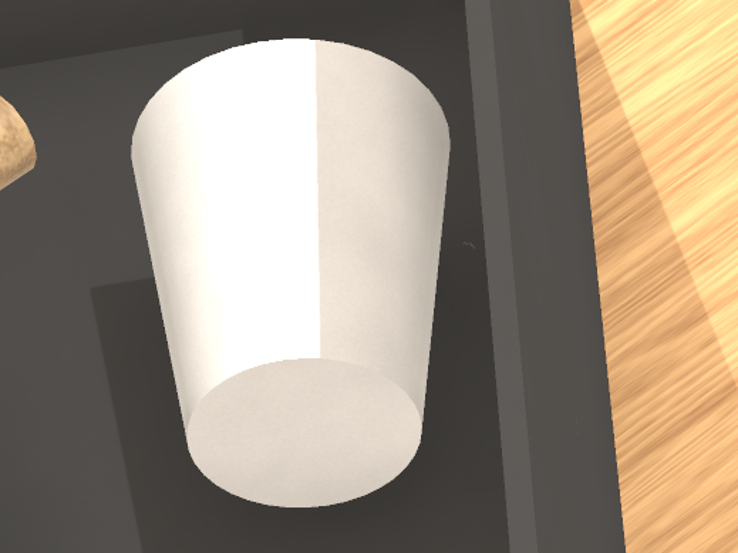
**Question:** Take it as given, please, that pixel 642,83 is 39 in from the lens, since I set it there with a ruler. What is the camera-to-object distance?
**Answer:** 39 in

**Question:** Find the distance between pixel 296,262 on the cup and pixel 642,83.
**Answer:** 4.9 in

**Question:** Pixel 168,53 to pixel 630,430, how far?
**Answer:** 5.9 in

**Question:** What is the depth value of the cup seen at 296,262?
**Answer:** 35.3 in

